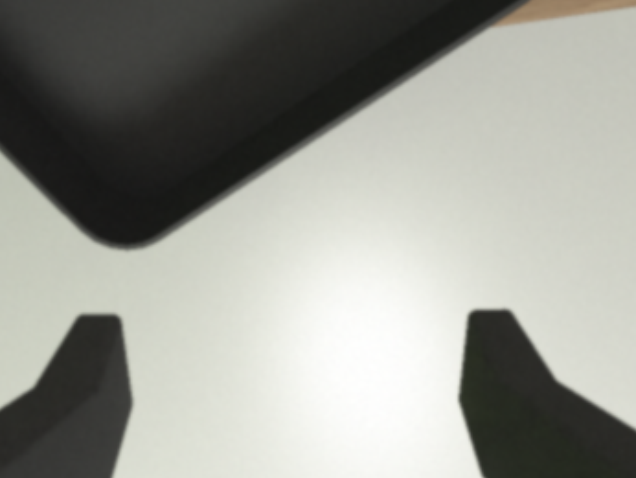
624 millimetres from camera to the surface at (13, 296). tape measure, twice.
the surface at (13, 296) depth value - 624 millimetres
